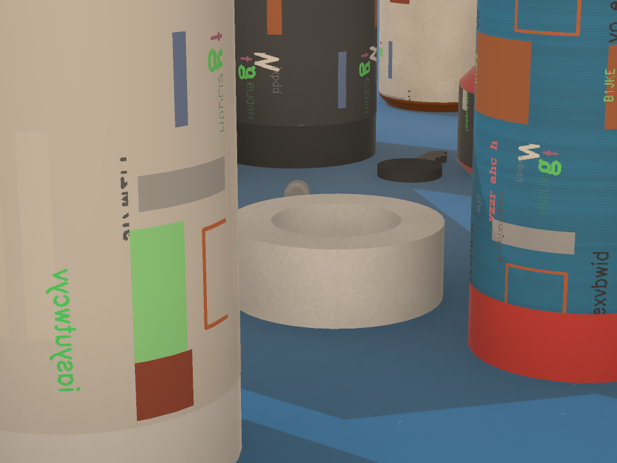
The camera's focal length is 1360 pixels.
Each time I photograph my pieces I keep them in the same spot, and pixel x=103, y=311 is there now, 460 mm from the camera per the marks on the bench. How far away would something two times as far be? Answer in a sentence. That comes to 920 mm.
